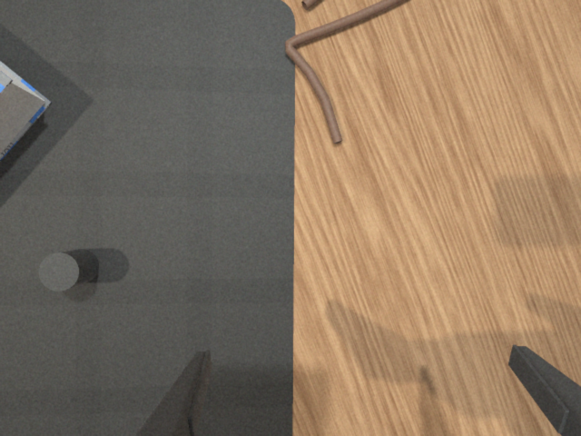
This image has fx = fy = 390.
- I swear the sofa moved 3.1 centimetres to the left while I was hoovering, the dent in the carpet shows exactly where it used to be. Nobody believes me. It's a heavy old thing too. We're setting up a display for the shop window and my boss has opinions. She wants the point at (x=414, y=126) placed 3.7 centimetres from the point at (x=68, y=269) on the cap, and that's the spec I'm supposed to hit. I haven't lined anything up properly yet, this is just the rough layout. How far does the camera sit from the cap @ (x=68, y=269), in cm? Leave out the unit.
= 18
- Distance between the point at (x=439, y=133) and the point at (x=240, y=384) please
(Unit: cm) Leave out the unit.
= 17.4
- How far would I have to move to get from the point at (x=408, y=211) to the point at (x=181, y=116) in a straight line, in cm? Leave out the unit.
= 13.3
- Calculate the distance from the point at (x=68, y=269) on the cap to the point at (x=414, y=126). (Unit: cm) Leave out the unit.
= 18.9
